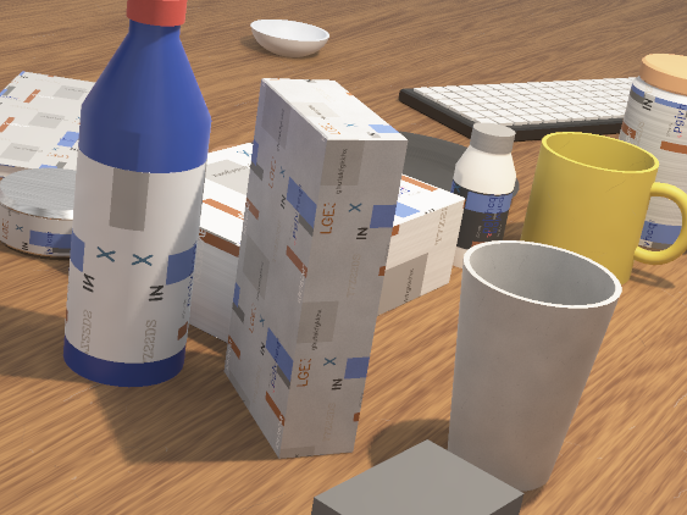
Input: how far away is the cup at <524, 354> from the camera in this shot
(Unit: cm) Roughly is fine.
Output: About 64 centimeters
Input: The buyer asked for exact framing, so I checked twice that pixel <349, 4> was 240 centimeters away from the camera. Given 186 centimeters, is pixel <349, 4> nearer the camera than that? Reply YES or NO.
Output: NO
